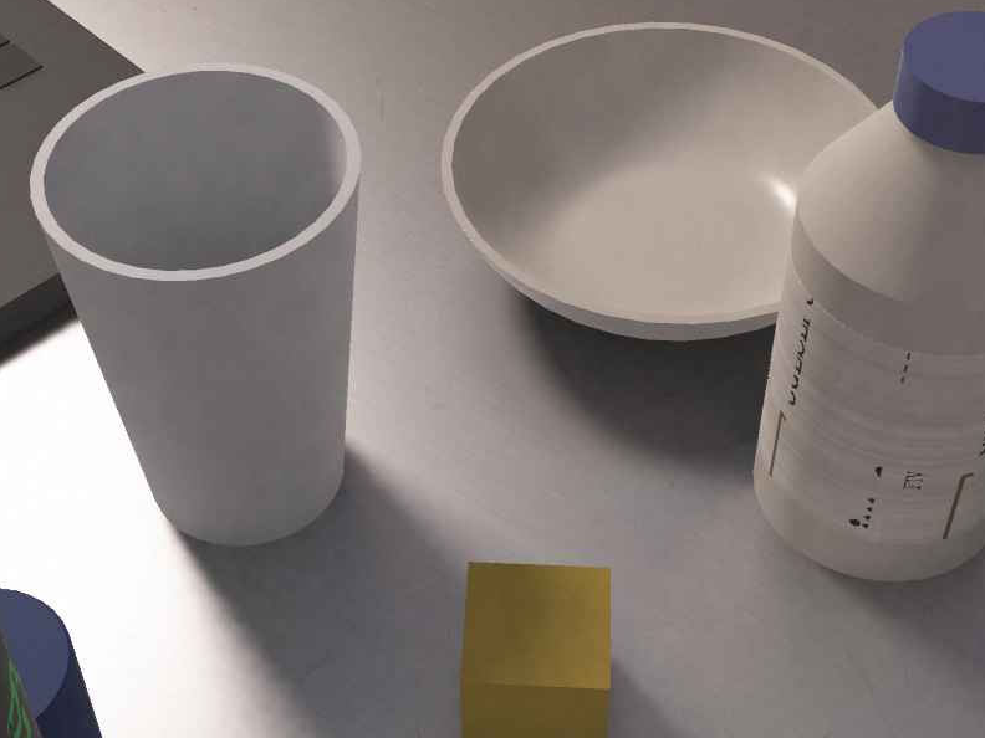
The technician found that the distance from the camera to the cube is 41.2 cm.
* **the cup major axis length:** 12.5 cm.
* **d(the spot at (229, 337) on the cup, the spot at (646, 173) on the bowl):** 20.9 cm.
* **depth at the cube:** 41.2 cm.
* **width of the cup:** 6.9 cm.
